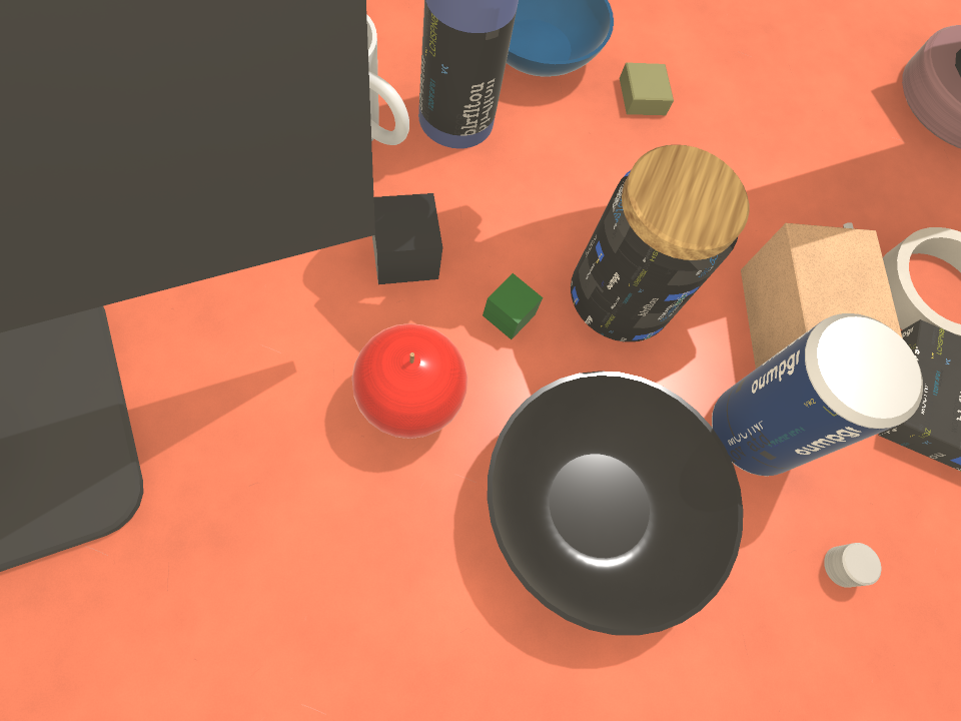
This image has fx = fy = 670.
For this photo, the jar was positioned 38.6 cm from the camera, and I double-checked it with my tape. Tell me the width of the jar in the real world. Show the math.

Distance ≈ 38.6 cm (as stated)
Endpoints: (608, 203), (702, 283)
Size in pixels = √((702 − 608)² + (283 − 203)²) = 123 px
Real size = distance × size in pixels ÷ focal length = 38.6 × 123 ÷ 670 = 7.1 cm
